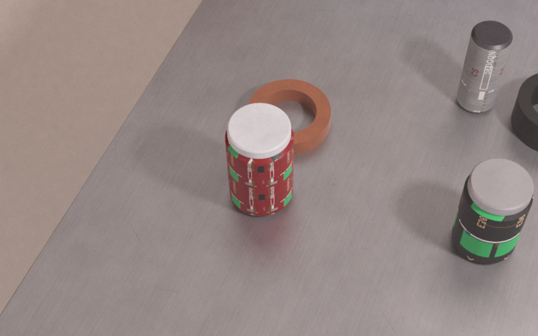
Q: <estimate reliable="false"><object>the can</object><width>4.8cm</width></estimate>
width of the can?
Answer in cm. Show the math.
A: Distance from the camera ~ 120.7 cm
Edge pixels: (464, 61), (502, 72)
Span in the image = sqrt((502 - 464)**2 + (72 - 61)**2) = 40 px
Focal length ~ 910 px
True span = distance from the camera * span in the image / focal length = 120.7 * 40 / 910 = 5.3 cm
